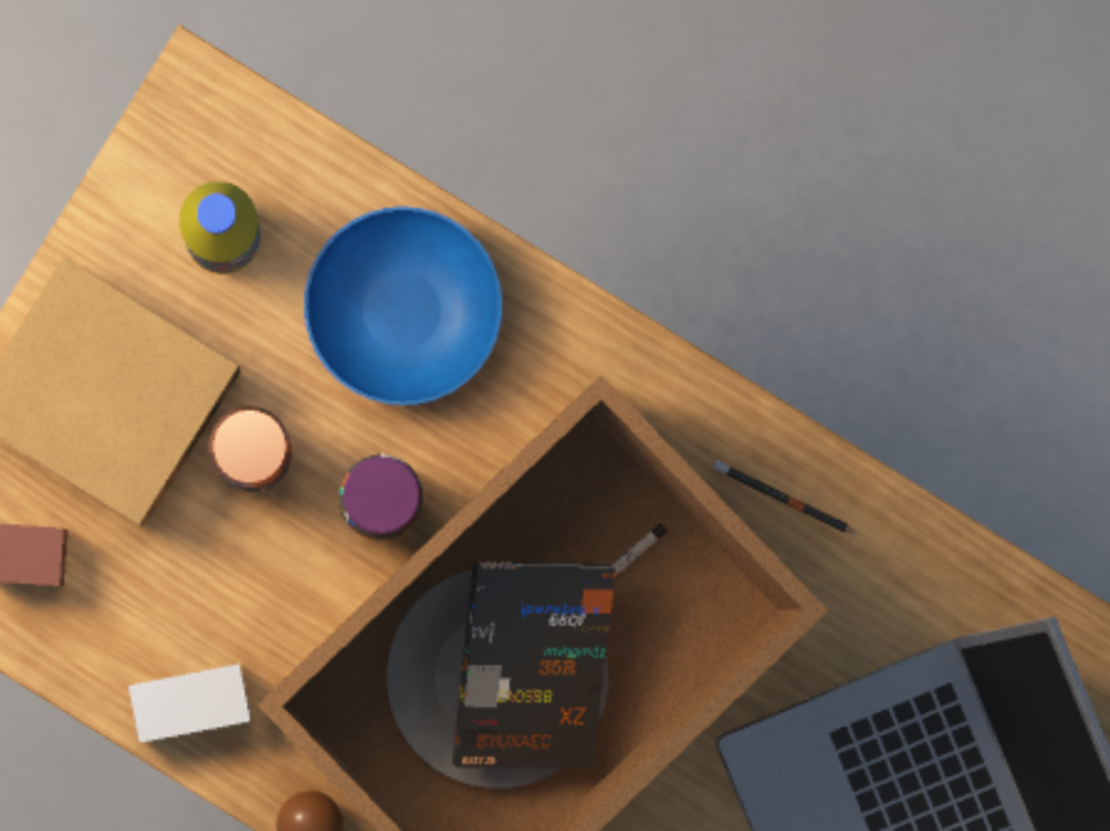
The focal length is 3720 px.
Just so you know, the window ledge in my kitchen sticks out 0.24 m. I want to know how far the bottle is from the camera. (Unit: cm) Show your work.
Real size ~ 6.2 cm
Opposite edges: (181, 227), (258, 227)
Size in pixels = 258 - 181 = 77 px
Distance from the camera = focal length * real size / size in pixels = 3720 * 6.2 / 77 = 299.5 cm
